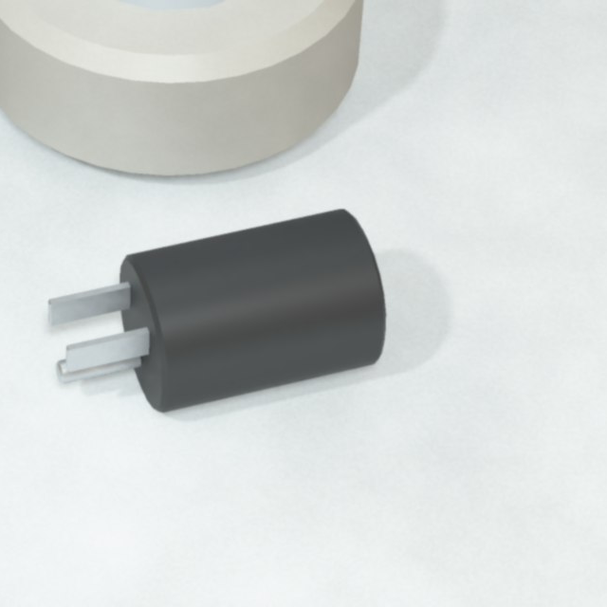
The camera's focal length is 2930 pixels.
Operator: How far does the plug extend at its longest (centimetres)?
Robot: approx. 6 centimeters
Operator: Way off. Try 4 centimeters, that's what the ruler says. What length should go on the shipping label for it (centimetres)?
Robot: 4 centimeters
